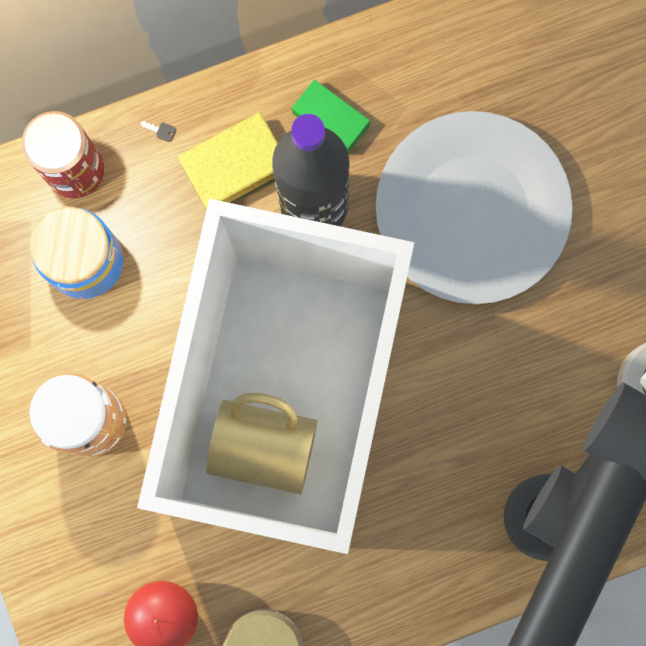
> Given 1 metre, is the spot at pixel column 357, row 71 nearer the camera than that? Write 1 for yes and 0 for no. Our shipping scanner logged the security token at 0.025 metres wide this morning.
0
